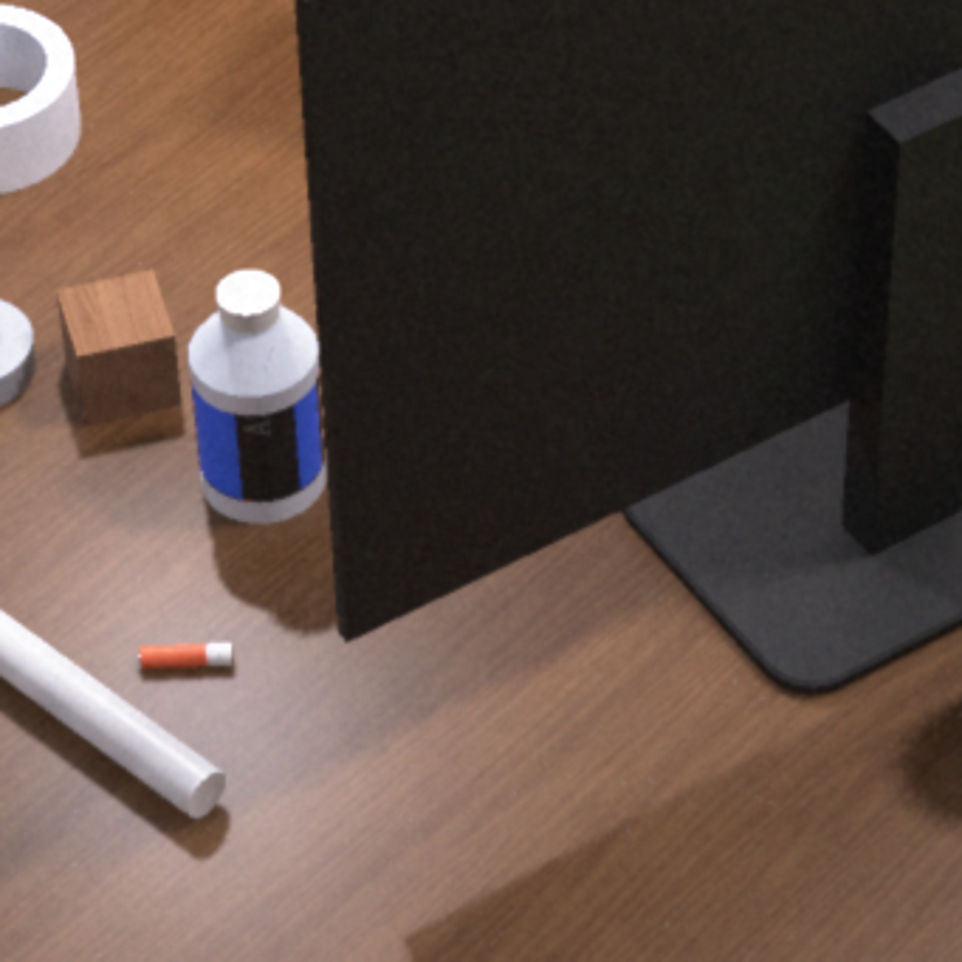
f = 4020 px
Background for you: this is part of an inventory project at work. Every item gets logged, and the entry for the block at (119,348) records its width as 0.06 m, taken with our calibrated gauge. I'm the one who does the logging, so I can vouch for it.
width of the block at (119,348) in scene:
0.06 m
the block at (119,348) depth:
2.19 m
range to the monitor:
1.94 m
